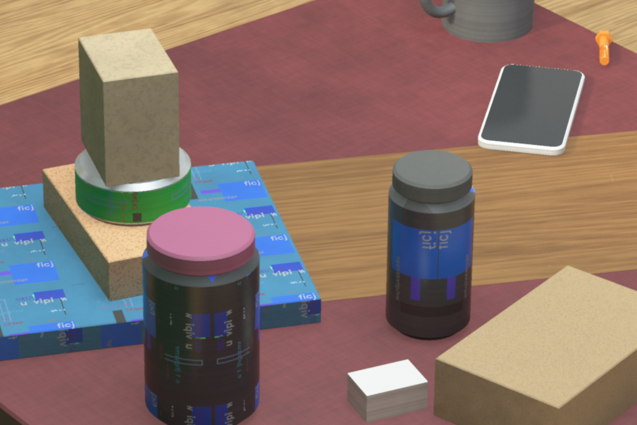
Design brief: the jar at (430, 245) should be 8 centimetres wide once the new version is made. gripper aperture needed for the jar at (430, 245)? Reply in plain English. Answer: The width across the jar at (430, 245) works out to 6 centimetres.
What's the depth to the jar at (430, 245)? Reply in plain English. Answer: The jar at (430, 245) is at a depth of 213 centimetres.
